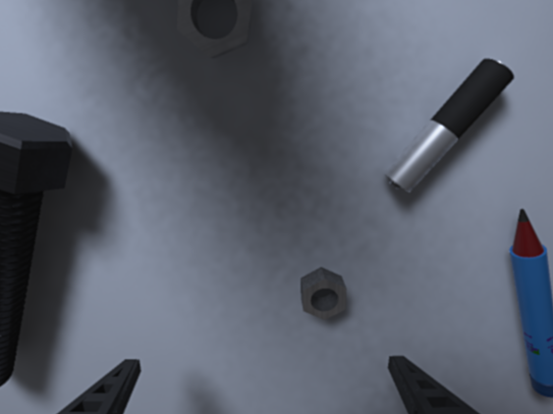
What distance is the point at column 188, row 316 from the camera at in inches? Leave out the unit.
6
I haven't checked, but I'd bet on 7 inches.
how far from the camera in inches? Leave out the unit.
6
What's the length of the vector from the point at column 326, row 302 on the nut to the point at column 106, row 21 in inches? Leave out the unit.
5
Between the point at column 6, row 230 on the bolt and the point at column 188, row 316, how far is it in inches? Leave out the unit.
3
